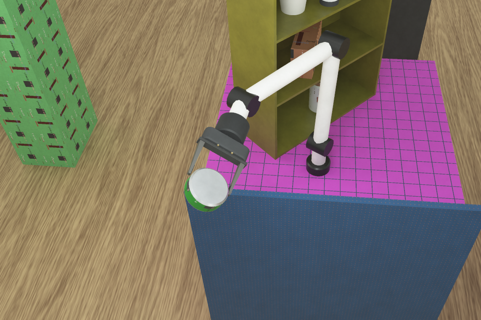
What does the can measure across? 83 millimeters
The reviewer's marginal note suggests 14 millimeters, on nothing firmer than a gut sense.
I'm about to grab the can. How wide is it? 83 millimeters
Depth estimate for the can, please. 1006 millimeters
